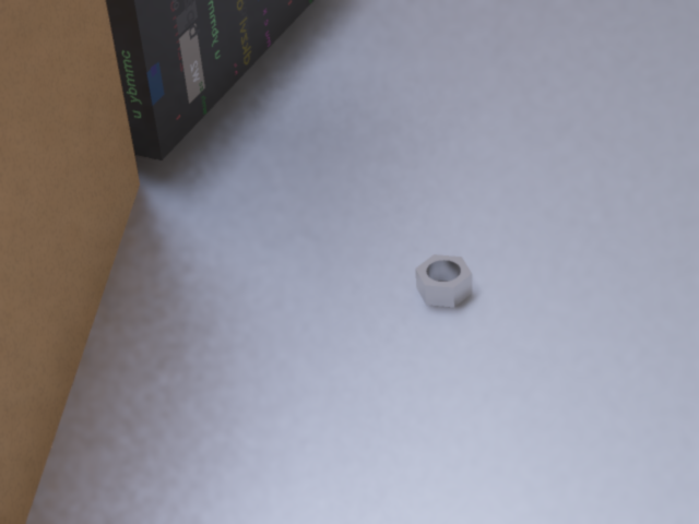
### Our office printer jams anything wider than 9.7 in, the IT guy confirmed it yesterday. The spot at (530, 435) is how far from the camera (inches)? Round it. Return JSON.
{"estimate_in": 13}

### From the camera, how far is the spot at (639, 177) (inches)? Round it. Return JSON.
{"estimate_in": 17}

